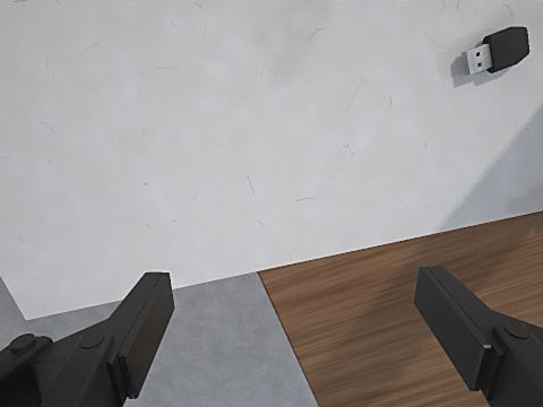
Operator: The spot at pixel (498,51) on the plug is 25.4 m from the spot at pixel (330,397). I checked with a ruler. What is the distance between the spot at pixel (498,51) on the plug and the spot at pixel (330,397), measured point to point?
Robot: That 25.4 m doesn't fit this picture. I'd estimate 25.4 cm.
